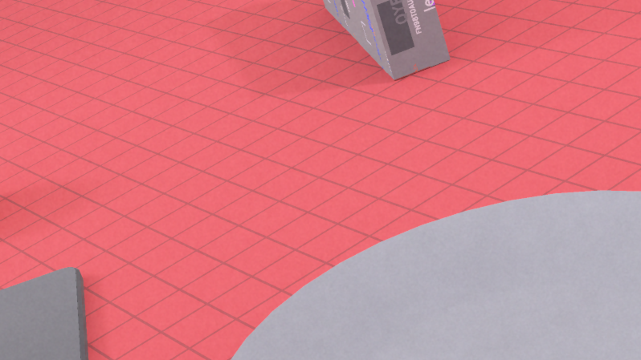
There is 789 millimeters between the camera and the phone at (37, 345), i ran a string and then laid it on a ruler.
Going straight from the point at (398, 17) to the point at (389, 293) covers 283 millimeters.
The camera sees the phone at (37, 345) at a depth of 789 millimeters.
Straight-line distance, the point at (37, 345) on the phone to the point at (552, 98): 318 millimeters.
